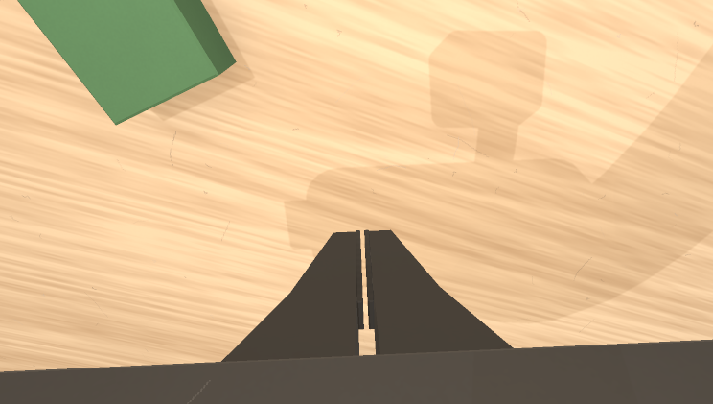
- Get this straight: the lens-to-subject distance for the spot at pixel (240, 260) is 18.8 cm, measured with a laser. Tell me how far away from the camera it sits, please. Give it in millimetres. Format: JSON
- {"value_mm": 188}
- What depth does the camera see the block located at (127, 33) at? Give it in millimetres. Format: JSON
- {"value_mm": 116}
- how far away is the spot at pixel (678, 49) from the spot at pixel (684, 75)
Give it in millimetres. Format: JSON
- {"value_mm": 11}
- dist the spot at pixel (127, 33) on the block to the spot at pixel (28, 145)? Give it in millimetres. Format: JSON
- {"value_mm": 81}
